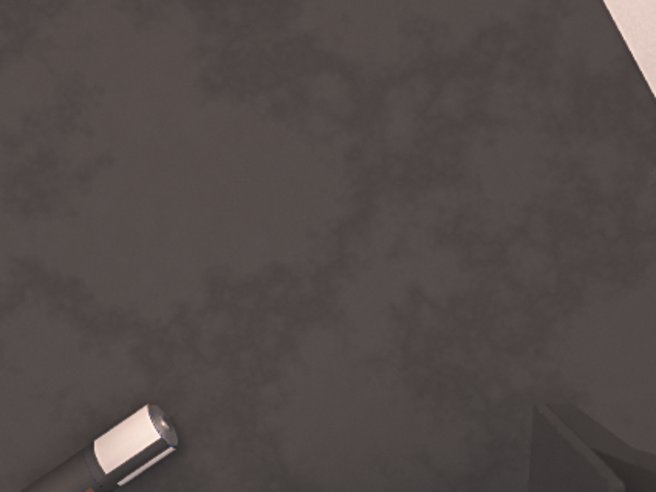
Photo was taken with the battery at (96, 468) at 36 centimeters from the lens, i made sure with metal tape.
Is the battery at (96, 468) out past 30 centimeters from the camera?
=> yes
